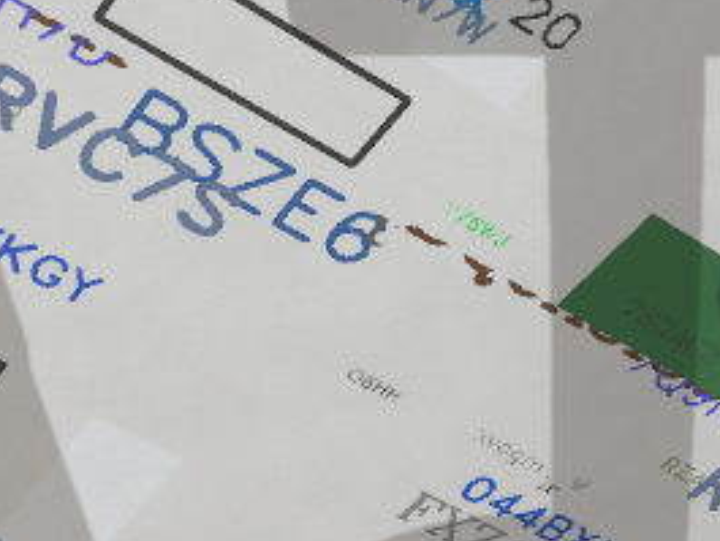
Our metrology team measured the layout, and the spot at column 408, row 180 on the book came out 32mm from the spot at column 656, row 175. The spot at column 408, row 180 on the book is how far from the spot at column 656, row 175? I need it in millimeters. 32mm
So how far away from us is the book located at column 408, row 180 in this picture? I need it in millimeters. 192mm
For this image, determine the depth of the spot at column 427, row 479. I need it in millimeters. 227mm
